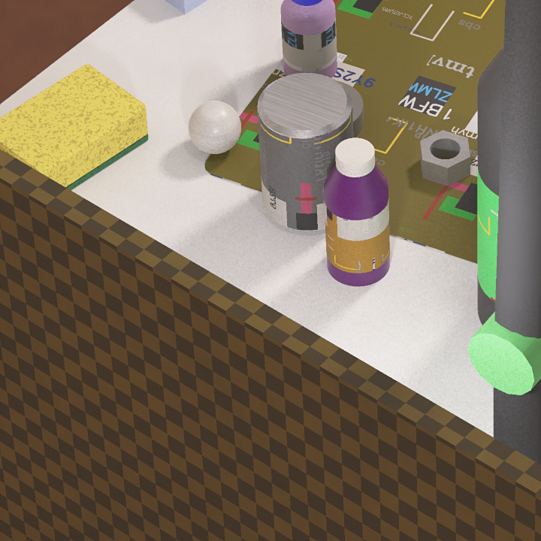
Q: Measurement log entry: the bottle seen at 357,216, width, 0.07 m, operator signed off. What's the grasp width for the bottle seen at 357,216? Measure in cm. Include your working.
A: Physical size ~ 7.0 cm (your figure)
So the width is 7.0 cm.
